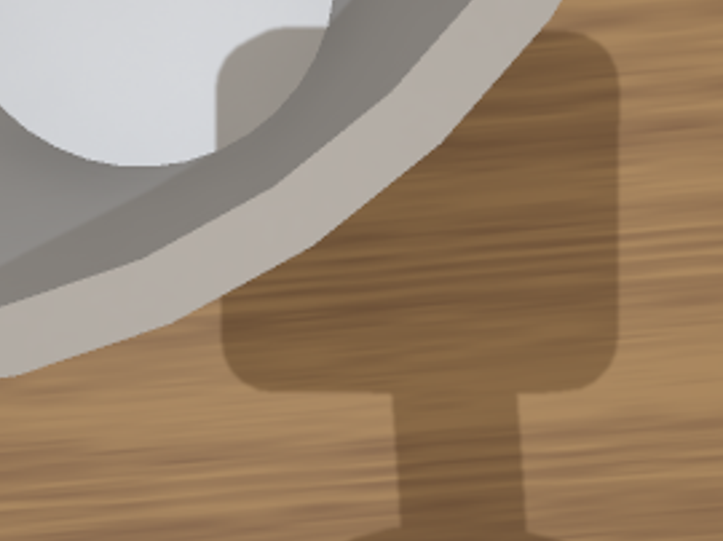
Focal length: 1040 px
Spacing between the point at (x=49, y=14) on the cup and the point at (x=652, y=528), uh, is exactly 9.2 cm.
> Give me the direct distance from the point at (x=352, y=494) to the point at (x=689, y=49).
Straight line: 6.5 cm.
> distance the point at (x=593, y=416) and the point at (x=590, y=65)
Straight line: 4.1 cm.
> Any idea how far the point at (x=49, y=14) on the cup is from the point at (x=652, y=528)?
The answer is 9.2 cm.
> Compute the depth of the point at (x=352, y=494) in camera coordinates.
It's 12.4 cm away.
